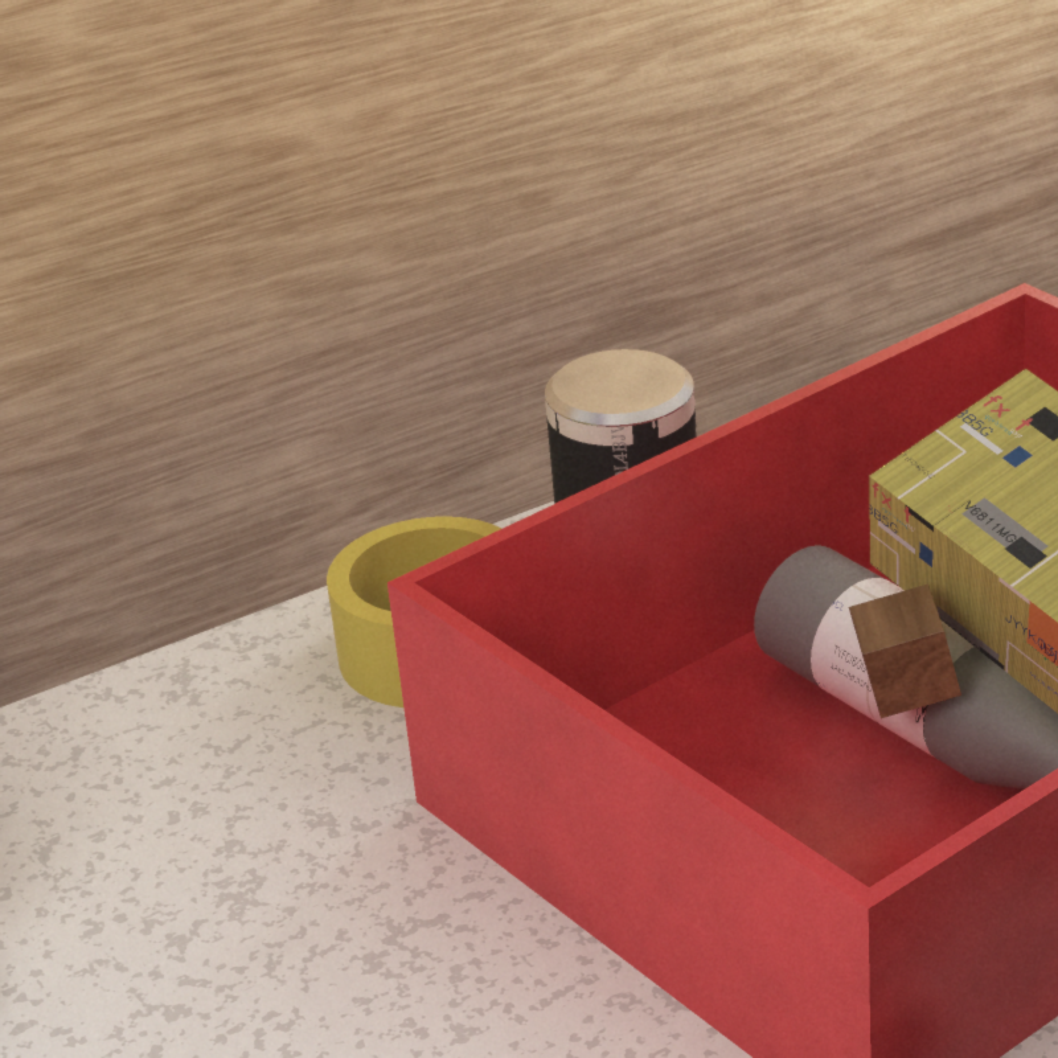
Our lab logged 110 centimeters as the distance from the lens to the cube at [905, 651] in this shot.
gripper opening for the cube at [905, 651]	3.5 centimeters
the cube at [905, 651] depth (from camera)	110 centimeters
